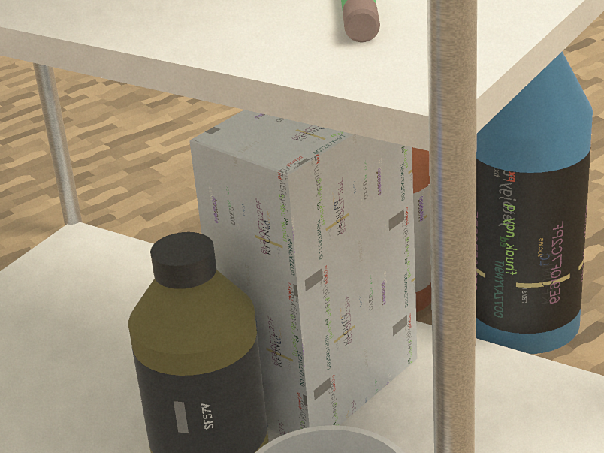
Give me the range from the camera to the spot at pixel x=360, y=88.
The camera is separated from the spot at pixel x=360, y=88 by 0.343 metres.
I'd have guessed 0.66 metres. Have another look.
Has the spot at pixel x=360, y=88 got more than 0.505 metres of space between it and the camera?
No
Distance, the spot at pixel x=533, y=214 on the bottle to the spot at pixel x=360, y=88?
A string stretched from the spot at pixel x=533, y=214 on the bottle to the spot at pixel x=360, y=88 would measure 0.362 metres.
